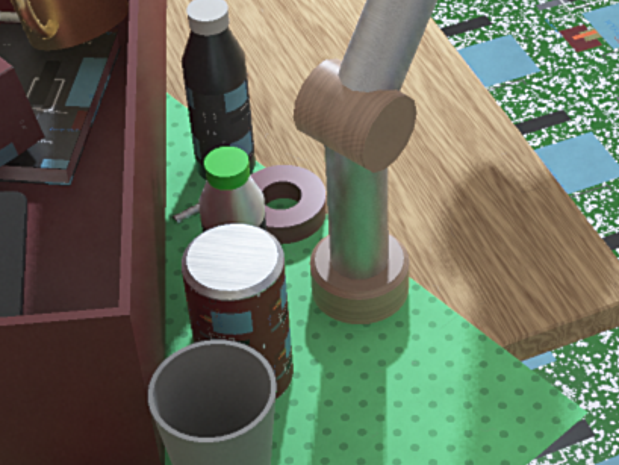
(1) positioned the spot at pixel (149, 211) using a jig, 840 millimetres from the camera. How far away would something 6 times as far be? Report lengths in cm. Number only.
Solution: 504
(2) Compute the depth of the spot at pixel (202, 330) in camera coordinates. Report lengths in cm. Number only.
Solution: 79.3
